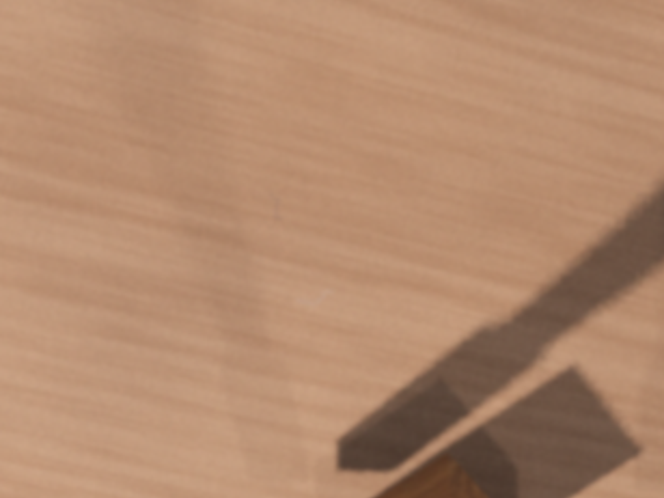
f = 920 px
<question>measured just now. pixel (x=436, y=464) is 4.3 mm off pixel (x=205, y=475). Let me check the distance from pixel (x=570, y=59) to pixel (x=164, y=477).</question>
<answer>10.2 centimetres</answer>
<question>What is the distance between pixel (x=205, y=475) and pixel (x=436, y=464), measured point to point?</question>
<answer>4.3 mm can't be right. It looks like about 4.3 centimetres.</answer>
